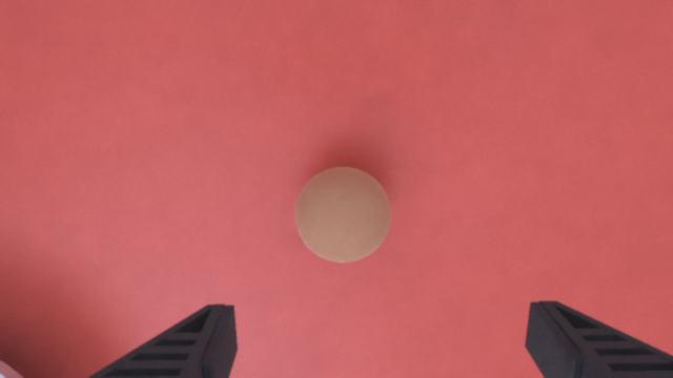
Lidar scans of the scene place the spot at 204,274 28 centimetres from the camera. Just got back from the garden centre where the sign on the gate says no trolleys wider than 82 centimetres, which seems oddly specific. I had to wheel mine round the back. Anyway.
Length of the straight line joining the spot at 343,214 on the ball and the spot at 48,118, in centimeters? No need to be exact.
About 17 centimetres
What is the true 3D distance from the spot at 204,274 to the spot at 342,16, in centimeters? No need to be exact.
About 16 centimetres
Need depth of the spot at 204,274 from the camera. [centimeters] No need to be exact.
28 centimetres
